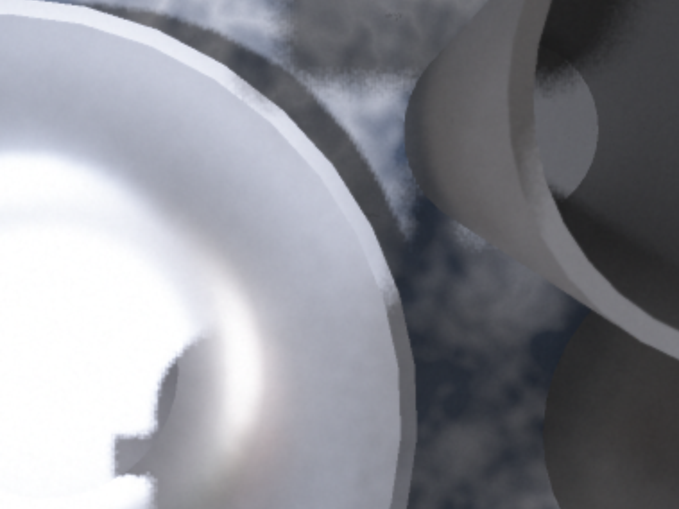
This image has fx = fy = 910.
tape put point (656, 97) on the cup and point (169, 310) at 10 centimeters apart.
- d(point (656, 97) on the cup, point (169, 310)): 10 centimeters
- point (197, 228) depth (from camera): 17.5 centimeters
